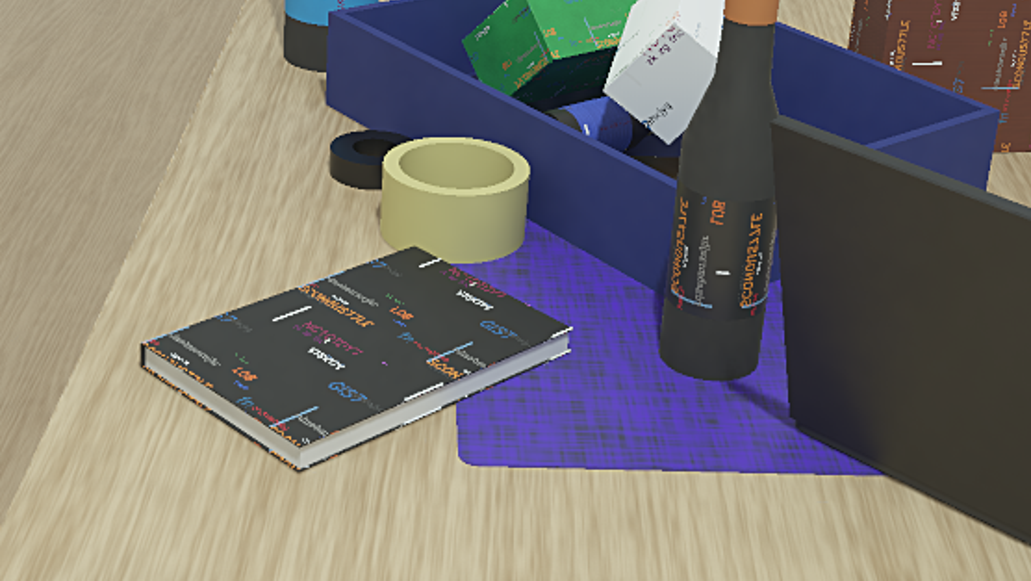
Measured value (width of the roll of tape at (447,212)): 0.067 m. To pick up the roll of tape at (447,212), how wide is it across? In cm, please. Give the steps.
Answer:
Actual size = 6.7 cm (given)
There's nothing to calculate: the width is 6.7 cm.
